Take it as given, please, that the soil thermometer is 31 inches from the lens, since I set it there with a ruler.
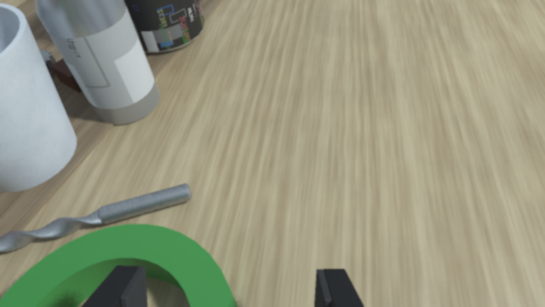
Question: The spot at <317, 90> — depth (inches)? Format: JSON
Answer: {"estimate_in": 10.9}

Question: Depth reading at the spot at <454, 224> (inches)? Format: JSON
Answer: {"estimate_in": 7.9}

